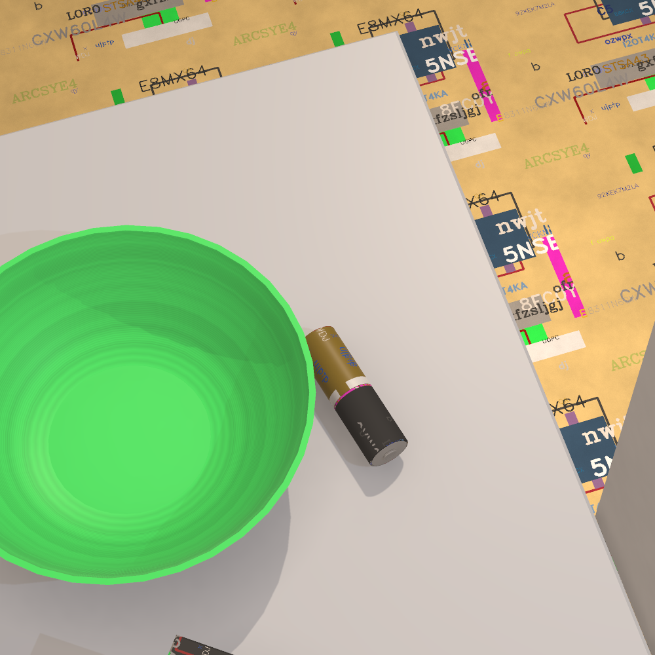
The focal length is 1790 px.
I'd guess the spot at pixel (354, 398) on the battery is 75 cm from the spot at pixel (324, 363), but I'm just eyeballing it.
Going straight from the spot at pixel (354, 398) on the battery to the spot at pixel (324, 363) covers 2.4 cm.
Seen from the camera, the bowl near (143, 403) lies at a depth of 86.3 cm.
